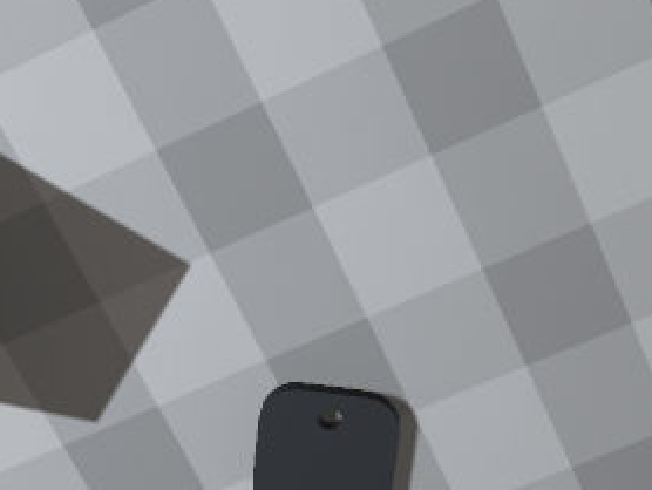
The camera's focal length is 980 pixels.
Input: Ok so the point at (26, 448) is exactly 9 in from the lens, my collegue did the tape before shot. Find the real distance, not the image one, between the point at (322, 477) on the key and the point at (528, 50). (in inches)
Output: 4 in
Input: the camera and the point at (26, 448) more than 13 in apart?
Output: no
